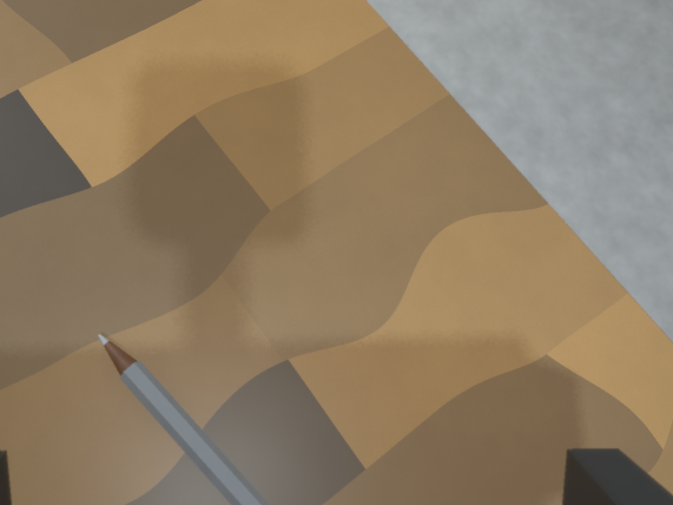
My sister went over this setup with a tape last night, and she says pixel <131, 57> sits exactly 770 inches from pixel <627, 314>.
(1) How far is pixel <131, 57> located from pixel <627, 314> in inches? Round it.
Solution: That 770 inches doesn't fit this picture. I'd estimate 9 inches.
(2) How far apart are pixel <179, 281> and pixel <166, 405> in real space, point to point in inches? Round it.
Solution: 2 inches
